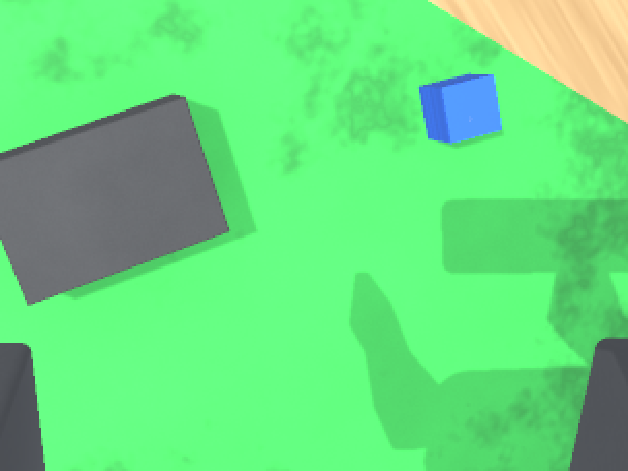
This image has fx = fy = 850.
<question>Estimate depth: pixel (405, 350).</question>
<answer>32.8 centimetres</answer>
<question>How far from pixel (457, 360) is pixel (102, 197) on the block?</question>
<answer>15.6 centimetres</answer>
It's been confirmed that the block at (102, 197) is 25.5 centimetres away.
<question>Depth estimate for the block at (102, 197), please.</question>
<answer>25.5 centimetres</answer>
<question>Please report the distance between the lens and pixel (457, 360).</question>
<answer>33.6 centimetres</answer>
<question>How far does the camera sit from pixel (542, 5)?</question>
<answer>31.8 centimetres</answer>
